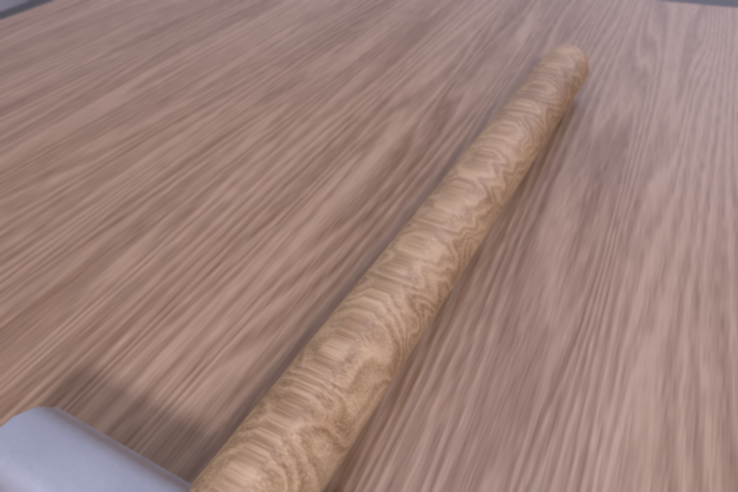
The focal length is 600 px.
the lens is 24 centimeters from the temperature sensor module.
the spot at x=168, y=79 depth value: 35.5 centimeters
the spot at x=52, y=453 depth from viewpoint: 12.9 centimeters
